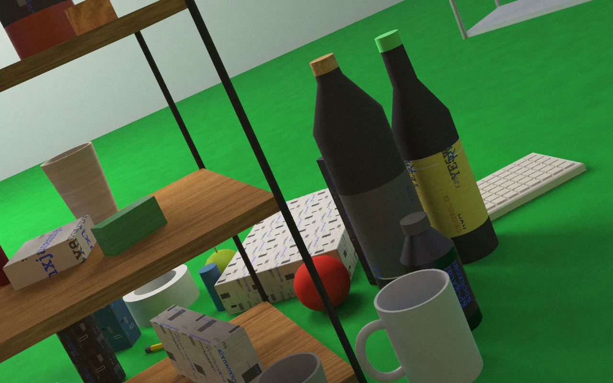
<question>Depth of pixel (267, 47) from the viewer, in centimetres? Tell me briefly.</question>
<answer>Its depth is about 433.5 cm.</answer>
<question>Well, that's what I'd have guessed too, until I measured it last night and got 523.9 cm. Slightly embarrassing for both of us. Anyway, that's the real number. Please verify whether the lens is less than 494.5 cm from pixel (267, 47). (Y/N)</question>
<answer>N</answer>
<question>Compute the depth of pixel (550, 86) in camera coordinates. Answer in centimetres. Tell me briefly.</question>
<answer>It's 187.7 cm away.</answer>
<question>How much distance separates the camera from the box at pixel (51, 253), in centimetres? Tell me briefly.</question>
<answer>The camera is 98.2 cm from the box at pixel (51, 253).</answer>
